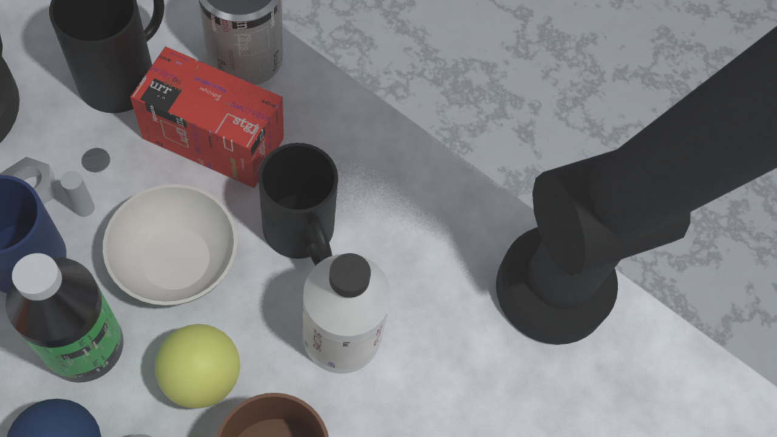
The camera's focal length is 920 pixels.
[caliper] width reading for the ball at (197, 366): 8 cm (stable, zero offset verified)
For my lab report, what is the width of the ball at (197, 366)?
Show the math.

Real size: about 8.0 cm (your figure)
There's nothing to calculate: the width is 8.0 cm.
